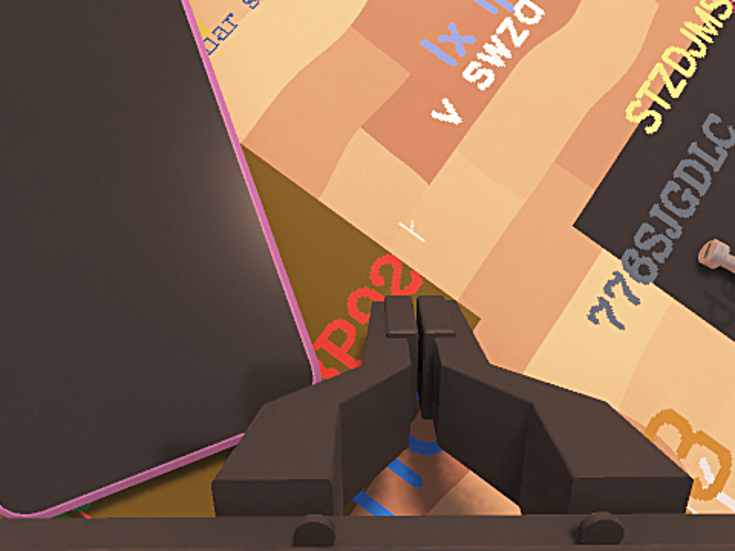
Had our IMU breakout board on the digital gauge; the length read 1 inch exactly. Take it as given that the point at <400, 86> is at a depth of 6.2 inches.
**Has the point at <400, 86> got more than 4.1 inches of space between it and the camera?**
Yes

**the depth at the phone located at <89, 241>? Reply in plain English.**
5.1 inches.

